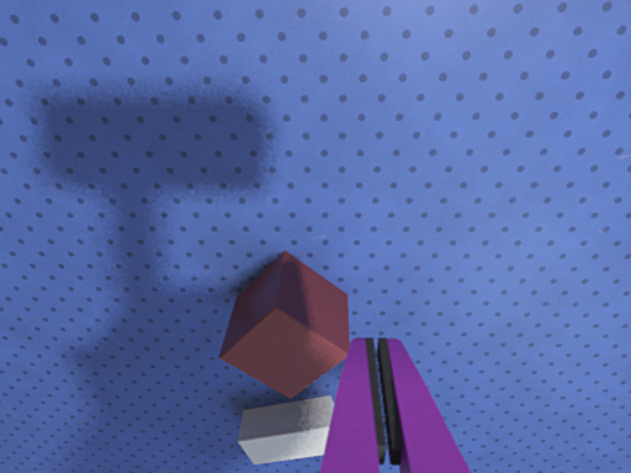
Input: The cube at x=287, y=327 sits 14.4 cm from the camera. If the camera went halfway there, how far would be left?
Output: That comes to 7.2 cm.
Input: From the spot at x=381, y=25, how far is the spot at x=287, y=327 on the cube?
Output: It comes to 9.9 cm.
